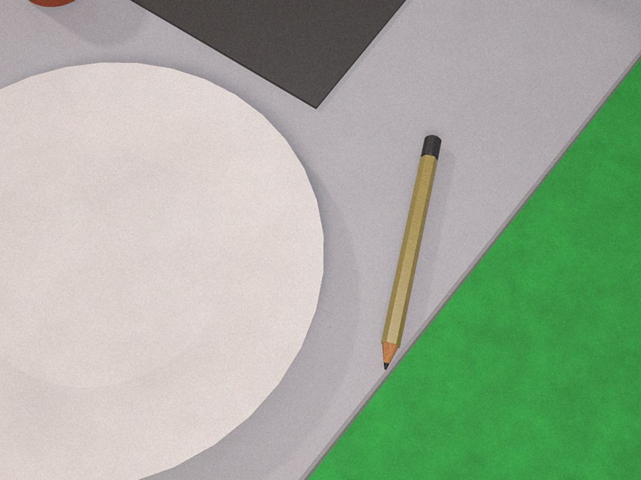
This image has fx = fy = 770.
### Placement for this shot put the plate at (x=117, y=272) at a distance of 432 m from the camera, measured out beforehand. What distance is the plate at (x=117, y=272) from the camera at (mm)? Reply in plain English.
432 m can't be right. It looks like about 432 mm.

